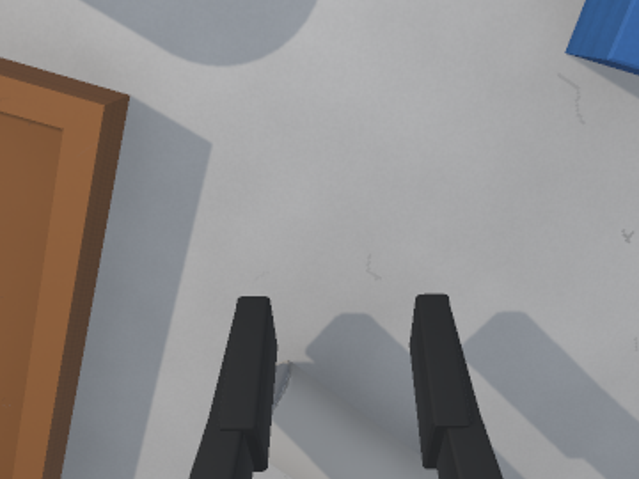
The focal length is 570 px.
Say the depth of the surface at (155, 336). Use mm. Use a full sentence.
The depth of the surface at (155, 336) is 139 mm.
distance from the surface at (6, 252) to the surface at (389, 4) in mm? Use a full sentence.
The direct distance between the surface at (6, 252) and the surface at (389, 4) works out to 99 mm.
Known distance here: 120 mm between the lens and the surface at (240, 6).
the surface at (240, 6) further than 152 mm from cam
No
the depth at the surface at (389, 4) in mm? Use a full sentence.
The range from the camera to the surface at (389, 4) is 119 mm.
